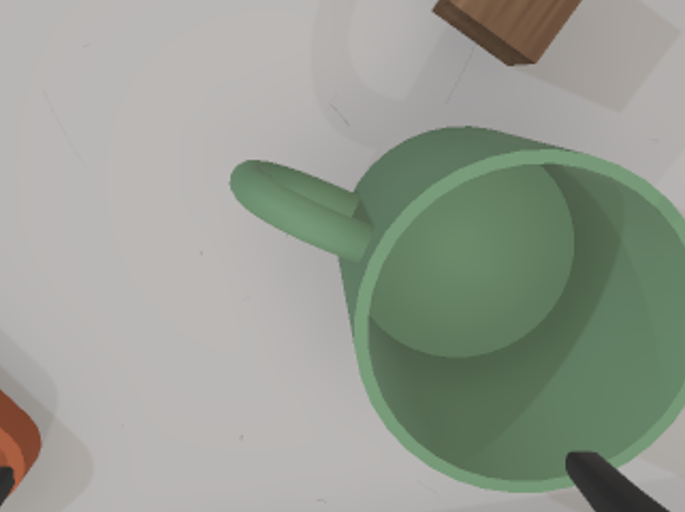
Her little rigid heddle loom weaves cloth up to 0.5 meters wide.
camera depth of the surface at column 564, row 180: 0.23 meters
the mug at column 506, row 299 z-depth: 0.25 meters
